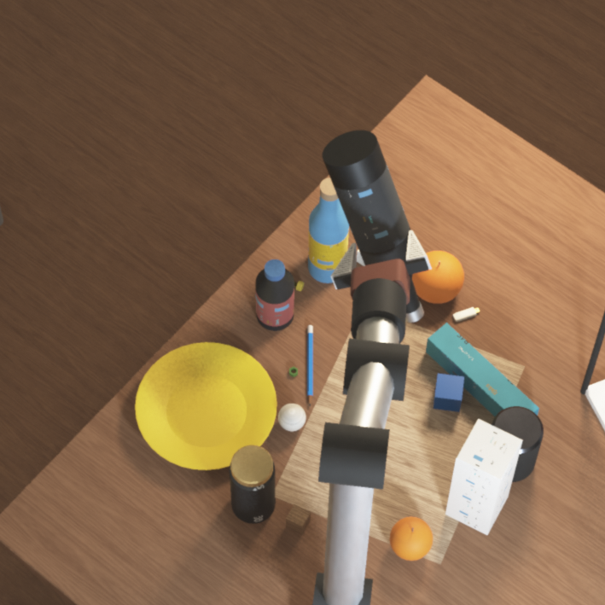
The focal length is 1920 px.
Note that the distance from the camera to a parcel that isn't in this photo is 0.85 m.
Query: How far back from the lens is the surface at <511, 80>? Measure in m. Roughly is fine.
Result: 4.1 m.
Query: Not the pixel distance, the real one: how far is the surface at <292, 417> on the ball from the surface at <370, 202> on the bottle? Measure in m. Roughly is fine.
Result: 0.4 m.
